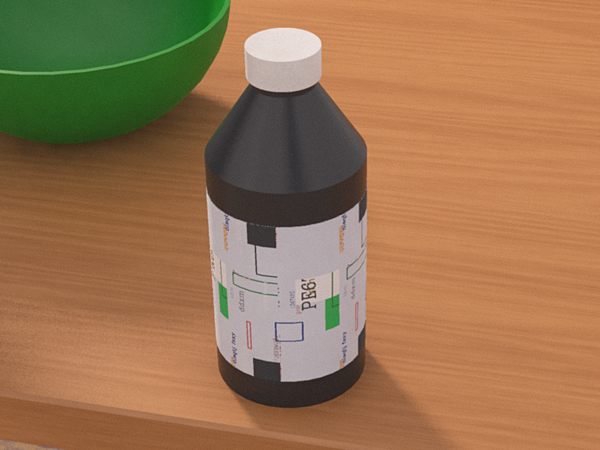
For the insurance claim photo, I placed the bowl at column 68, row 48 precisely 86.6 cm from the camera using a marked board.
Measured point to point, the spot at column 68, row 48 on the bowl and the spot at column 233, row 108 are 34.1 cm apart.
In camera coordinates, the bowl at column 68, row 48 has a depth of 86.6 cm.
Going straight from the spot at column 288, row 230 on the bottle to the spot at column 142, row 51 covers 34.6 cm.
